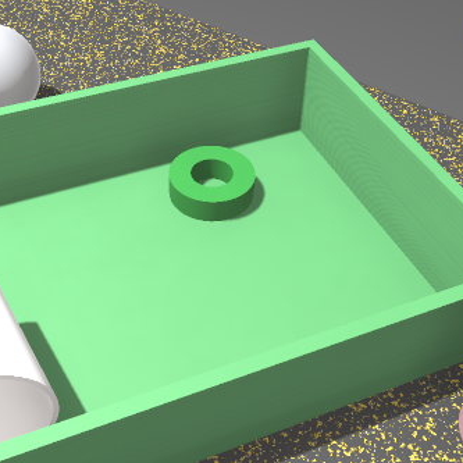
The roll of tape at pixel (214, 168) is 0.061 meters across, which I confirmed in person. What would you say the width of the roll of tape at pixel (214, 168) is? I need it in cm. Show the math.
Physical size ≈ 6.1 cm (your figure)
There's nothing to calculate: the width is 6.1 cm.
